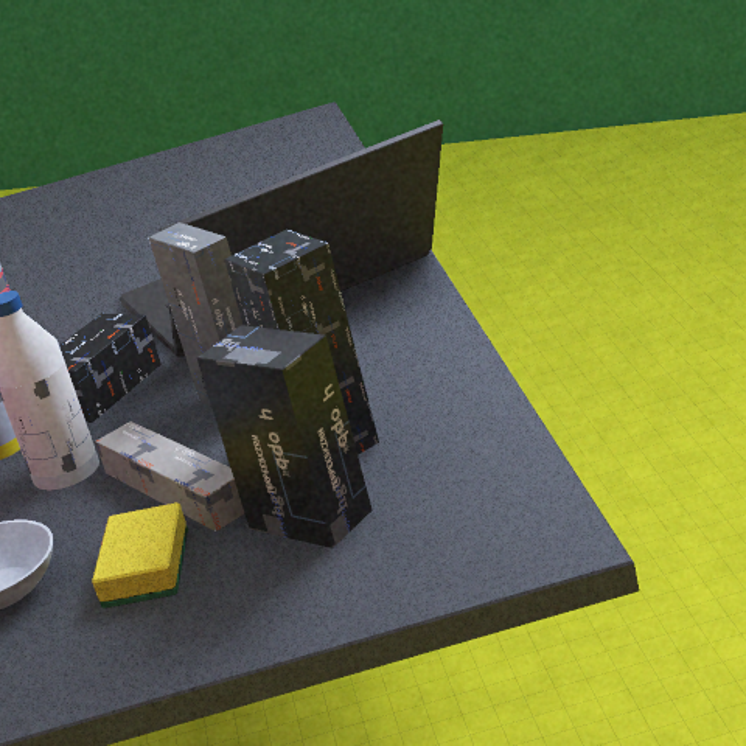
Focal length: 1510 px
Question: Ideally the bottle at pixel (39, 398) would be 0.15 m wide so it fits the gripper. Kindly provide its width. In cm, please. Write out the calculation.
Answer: Depth ≈ 146.8 cm
Edges: (4, 401), (69, 376)
Span in pixels = √((69 − 4)² + (401 − 376)²) = 70 px
Physical span = depth × span in pixels / focal length = 146.8 × 70 / 1510 = 6.8 cm
